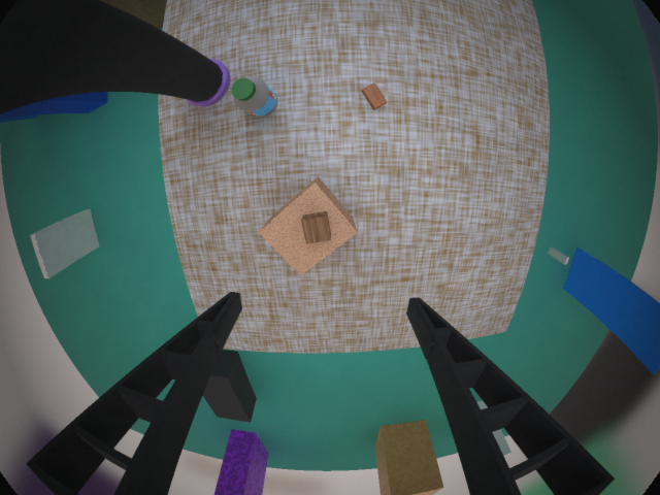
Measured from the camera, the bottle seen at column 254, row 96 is 10.9 inches away.
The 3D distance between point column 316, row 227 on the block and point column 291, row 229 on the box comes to 1.9 inches.
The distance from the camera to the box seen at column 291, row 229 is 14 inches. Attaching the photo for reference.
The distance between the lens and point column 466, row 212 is 16.9 inches.
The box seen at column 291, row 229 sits 14 inches from the camera.
